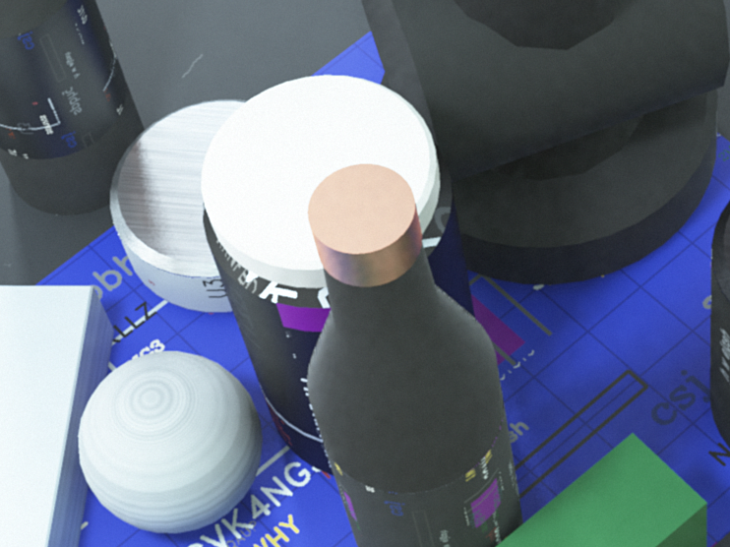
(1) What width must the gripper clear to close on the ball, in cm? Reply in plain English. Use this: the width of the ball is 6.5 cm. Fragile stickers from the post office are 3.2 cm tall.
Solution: 6.5 cm
